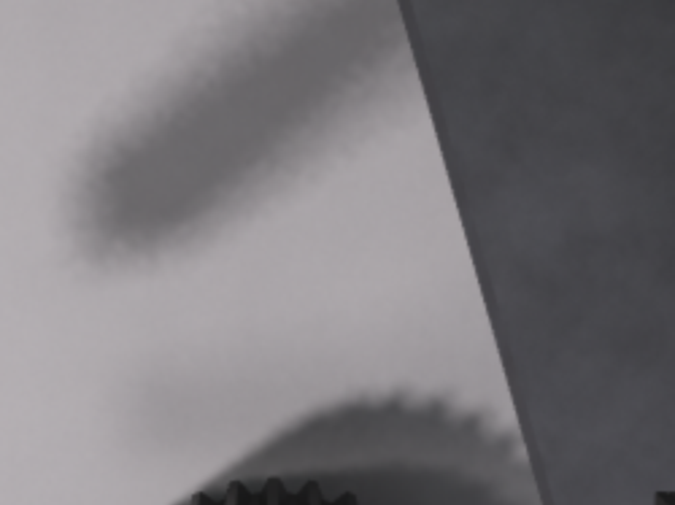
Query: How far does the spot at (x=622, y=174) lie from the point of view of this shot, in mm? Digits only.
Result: 976
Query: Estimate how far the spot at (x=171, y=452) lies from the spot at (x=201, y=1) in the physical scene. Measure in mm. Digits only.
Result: 64
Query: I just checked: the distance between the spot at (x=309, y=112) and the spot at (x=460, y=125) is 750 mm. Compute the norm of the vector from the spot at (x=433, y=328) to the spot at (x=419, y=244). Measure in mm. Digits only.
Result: 11
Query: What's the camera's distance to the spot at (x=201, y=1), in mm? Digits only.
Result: 144
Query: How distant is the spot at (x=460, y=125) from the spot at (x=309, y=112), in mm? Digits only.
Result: 750
